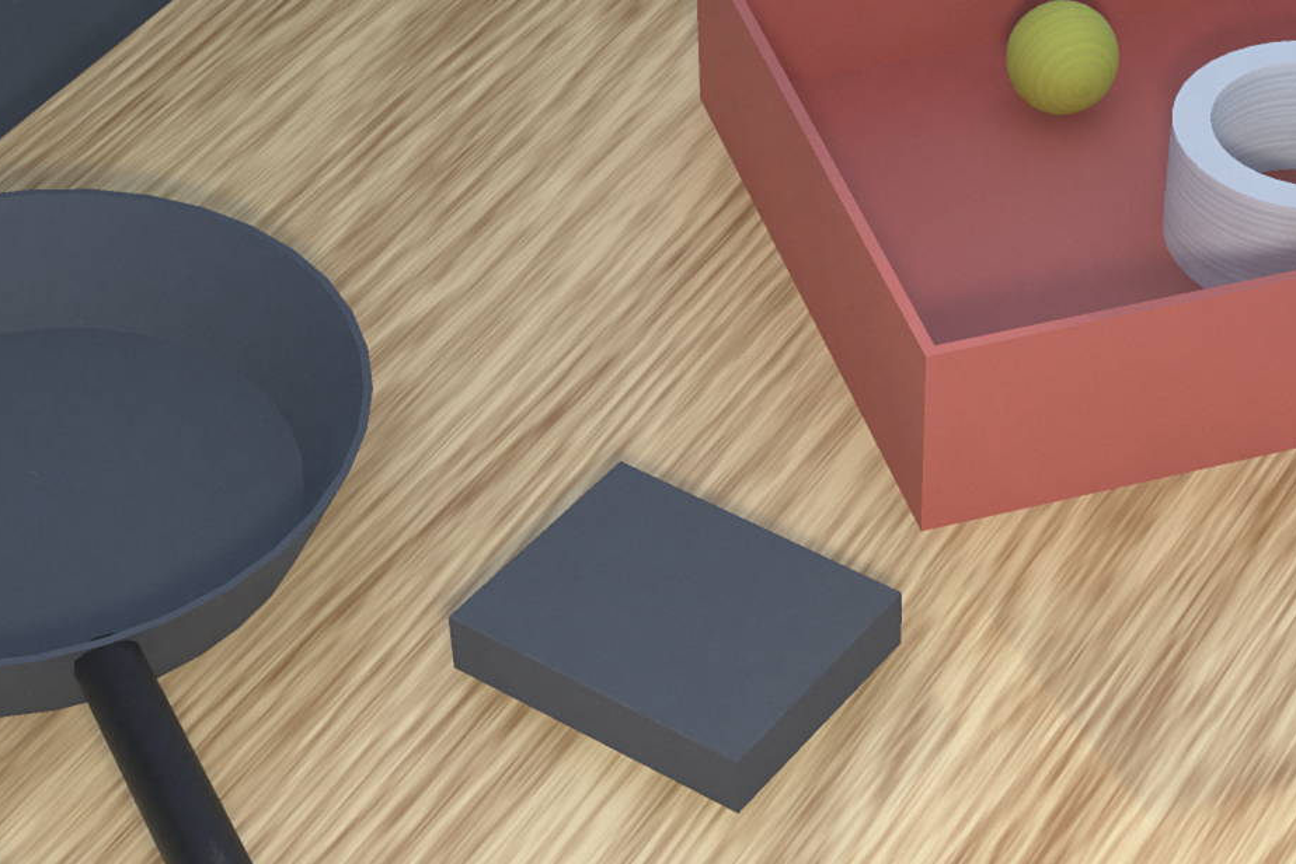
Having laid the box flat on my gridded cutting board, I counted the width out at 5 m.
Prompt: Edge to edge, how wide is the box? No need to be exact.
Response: I think there's been a mix-up: it looks like 5 inches, not 5 m.

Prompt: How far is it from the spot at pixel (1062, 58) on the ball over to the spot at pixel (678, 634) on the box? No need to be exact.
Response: 13 inches

